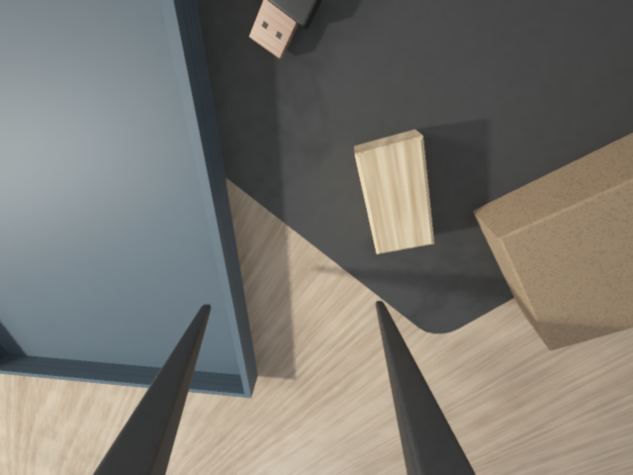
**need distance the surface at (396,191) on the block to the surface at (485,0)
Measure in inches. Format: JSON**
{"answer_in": 2.6}

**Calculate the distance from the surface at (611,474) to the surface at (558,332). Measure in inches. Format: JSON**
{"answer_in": 8.7}

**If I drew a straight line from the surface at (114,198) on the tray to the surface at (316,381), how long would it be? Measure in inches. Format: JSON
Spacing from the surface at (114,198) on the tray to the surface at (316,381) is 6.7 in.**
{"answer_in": 6.7}

